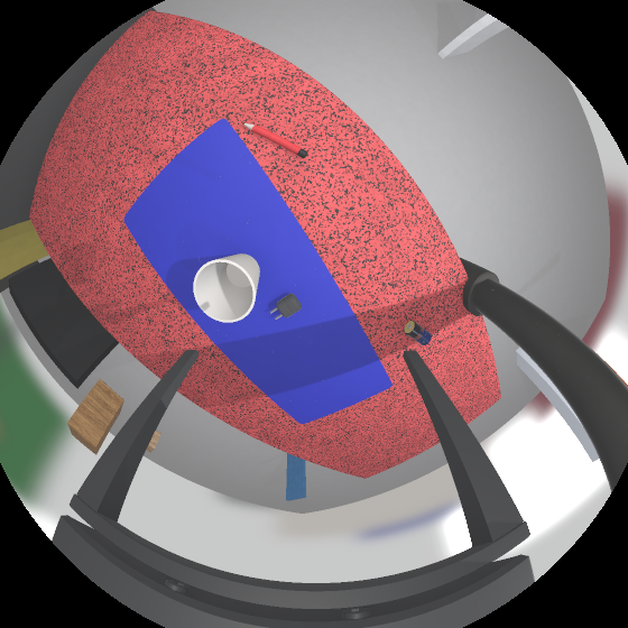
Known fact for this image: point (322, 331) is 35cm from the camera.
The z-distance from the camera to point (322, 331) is 35cm.
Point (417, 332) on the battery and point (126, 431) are 37cm apart.
